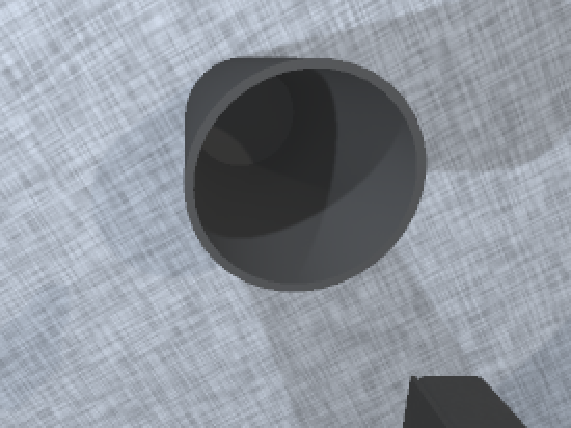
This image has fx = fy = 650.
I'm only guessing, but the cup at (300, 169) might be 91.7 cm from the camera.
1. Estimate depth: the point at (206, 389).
35.8 cm
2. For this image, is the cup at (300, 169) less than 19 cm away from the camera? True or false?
false
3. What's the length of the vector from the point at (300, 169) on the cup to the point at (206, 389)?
14.3 cm
